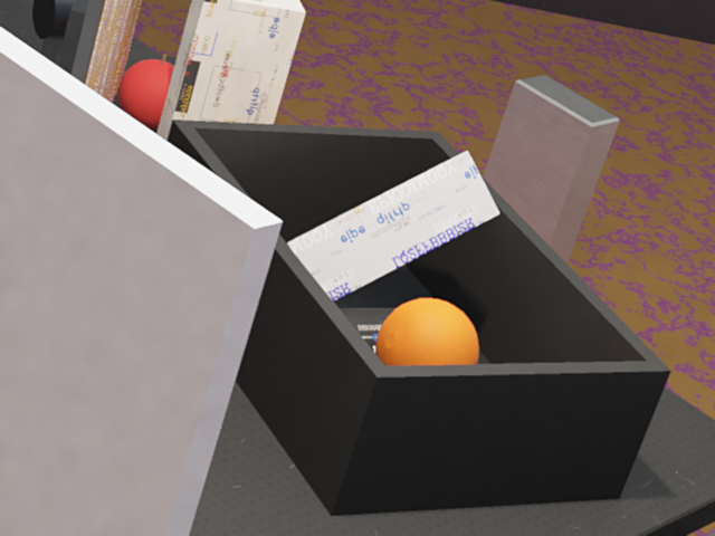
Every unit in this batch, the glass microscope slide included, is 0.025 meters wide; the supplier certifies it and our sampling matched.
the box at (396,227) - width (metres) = 0.06
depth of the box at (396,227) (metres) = 1.72
